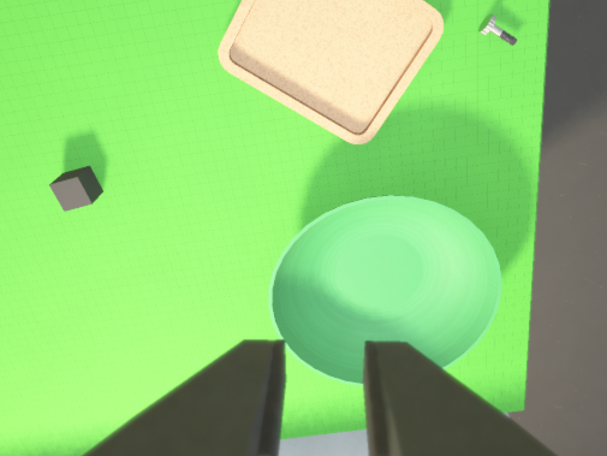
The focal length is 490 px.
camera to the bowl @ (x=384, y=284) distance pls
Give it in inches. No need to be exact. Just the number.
18
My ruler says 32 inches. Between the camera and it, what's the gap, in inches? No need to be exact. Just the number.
32
